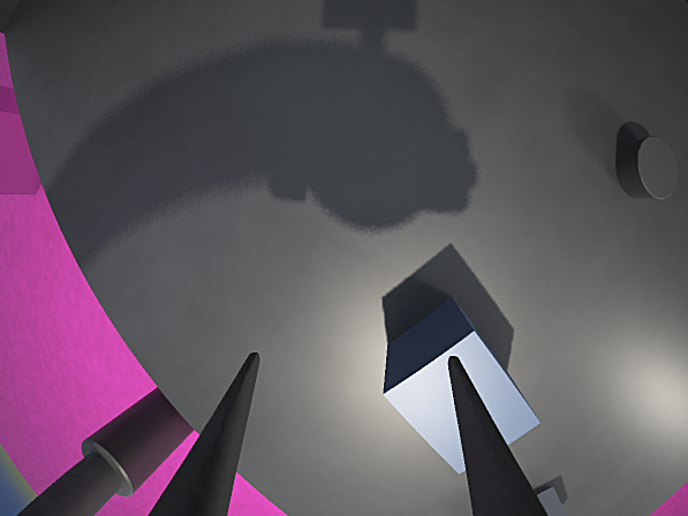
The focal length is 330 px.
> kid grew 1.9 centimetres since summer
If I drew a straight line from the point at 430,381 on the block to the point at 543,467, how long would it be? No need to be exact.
19 centimetres.
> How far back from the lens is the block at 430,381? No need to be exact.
15 centimetres.
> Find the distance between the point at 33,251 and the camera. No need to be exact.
122 centimetres.
